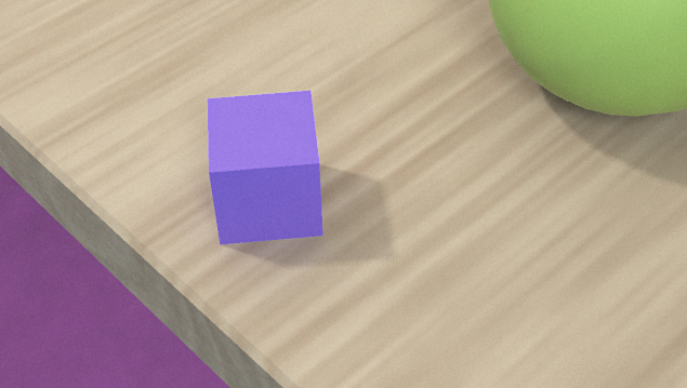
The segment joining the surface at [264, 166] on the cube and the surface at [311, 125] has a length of 0.7 in.
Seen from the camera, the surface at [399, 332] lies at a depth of 10.2 in.
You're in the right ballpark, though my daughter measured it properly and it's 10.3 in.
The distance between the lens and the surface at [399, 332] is 10.3 in.
